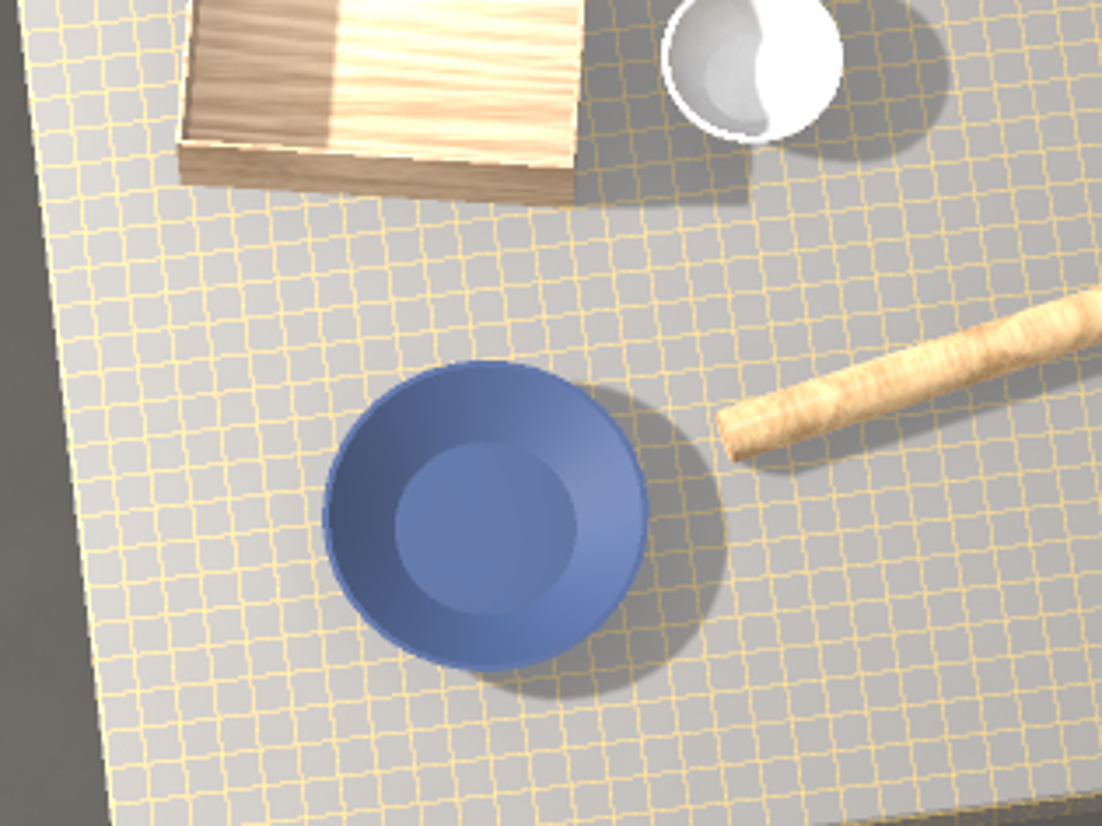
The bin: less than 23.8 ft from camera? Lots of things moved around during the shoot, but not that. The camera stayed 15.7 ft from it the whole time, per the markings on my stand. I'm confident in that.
Yes.
